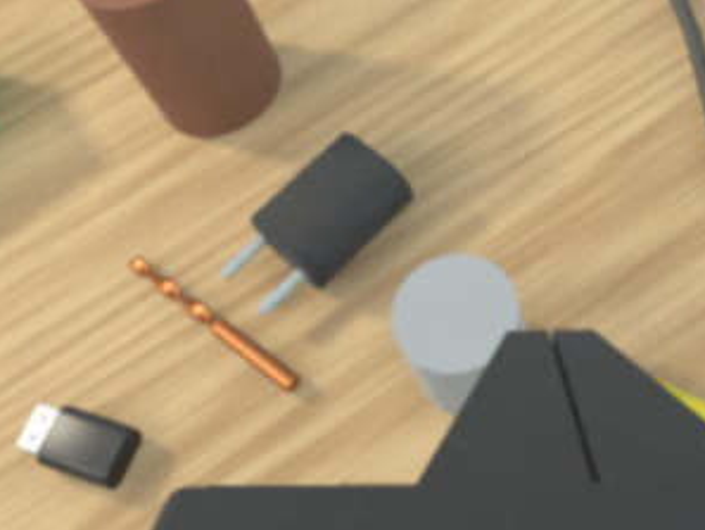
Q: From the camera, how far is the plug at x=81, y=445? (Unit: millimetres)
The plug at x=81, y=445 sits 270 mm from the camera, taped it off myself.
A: 270 mm.
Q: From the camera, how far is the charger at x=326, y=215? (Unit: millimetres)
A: 270 mm.
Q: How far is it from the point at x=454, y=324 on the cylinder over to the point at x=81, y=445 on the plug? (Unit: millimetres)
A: 109 mm.
